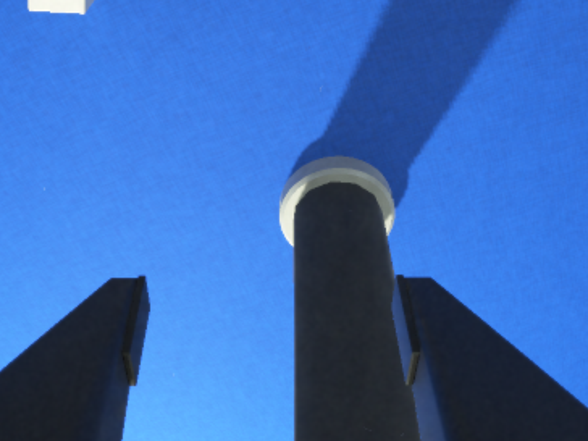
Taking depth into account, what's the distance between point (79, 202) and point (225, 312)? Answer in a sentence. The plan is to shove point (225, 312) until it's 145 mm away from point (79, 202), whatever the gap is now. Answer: The straight-line distance between point (79, 202) and point (225, 312) is 166 mm.
